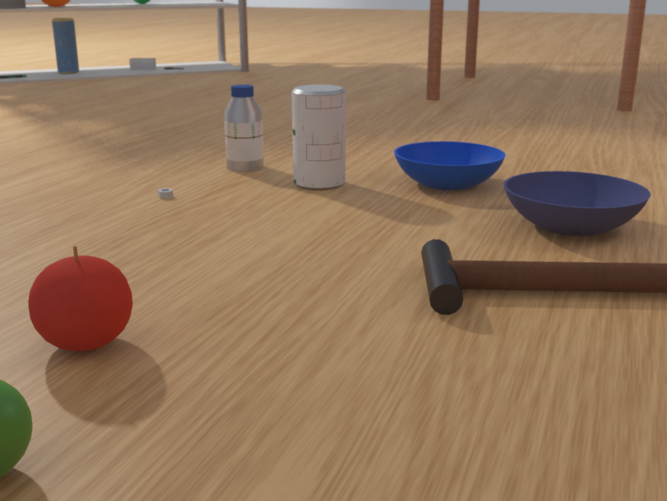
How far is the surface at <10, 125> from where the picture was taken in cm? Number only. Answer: 139.6
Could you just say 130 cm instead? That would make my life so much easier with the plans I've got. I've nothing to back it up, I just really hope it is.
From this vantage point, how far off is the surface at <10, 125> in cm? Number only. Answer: 139.6
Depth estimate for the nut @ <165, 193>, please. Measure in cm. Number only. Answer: 95.3
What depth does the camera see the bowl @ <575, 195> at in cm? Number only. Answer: 90
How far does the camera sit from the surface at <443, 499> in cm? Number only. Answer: 41.7
